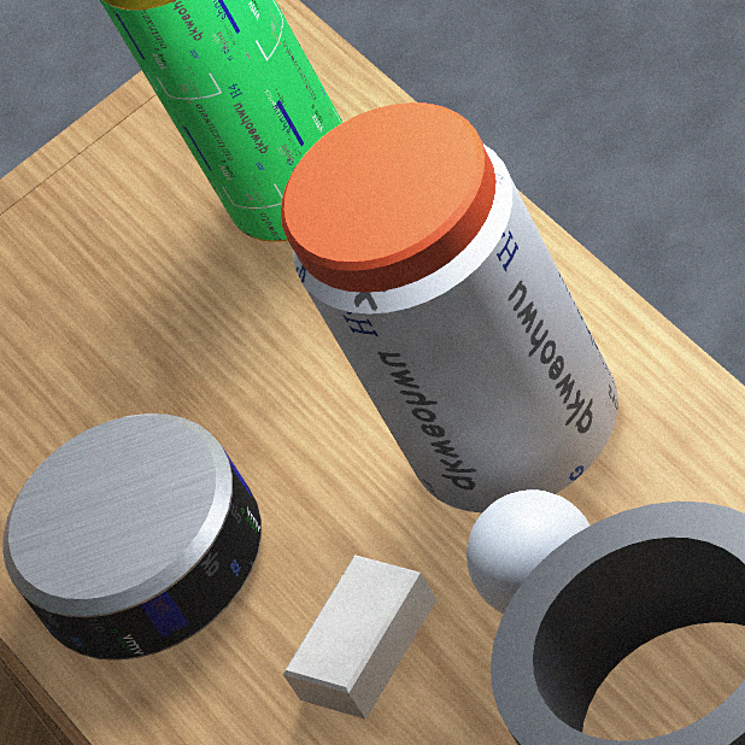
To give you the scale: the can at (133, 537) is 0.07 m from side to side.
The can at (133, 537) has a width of 0.07 m.
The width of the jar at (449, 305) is 0.06 m.
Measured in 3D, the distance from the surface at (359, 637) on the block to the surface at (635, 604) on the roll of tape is 0.08 m.
